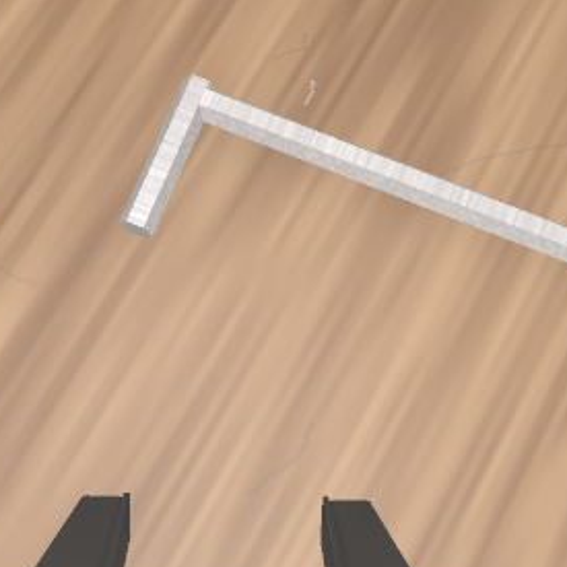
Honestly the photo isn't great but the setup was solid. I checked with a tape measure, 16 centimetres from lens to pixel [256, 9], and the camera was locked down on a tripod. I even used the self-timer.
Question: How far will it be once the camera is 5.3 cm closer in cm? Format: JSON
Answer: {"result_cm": 10.7}

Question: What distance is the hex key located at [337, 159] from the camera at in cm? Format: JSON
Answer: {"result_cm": 14.9}

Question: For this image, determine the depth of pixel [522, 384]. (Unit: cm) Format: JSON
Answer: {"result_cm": 14.7}

